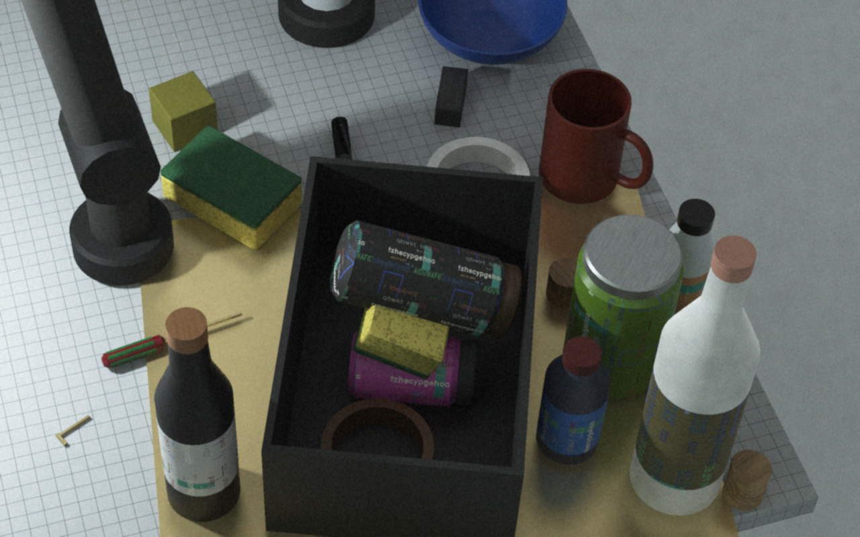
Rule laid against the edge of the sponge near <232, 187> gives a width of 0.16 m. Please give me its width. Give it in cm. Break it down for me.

Physical span ≈ 16.0 cm (given)
Answer: 16.0 cm
